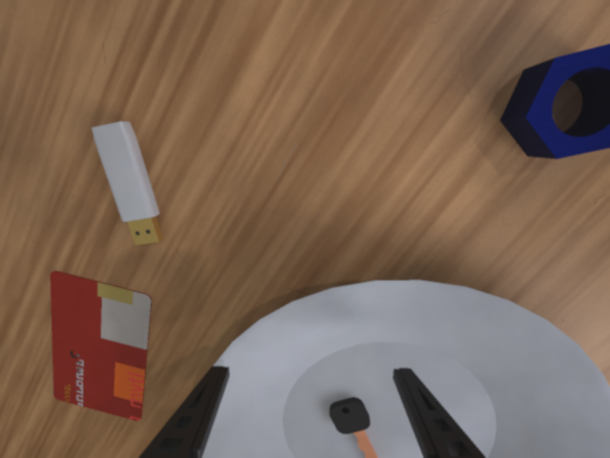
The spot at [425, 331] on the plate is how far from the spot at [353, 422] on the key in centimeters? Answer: 6.4 cm
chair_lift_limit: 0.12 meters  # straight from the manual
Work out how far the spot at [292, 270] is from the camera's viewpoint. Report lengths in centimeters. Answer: 14.3 cm
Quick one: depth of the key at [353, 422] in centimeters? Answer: 15.6 cm
